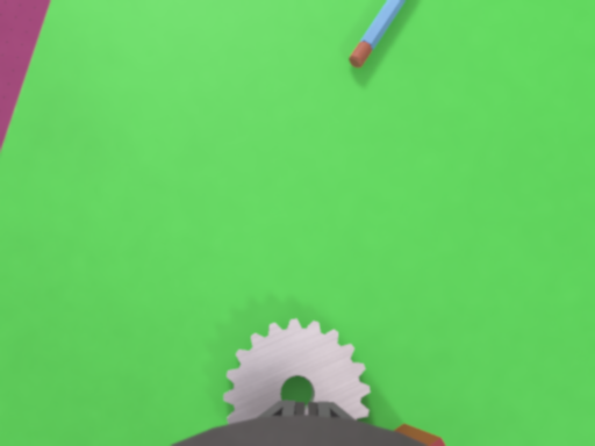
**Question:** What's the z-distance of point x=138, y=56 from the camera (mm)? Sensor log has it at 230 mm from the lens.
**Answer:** 230 mm

